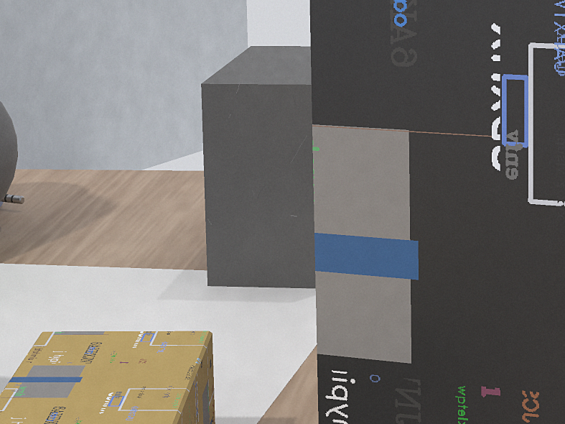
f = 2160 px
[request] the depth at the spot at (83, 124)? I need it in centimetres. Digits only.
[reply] 544.8
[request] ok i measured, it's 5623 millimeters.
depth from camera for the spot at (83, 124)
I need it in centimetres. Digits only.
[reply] 562.3
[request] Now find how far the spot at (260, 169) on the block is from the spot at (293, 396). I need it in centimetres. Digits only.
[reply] 14.4
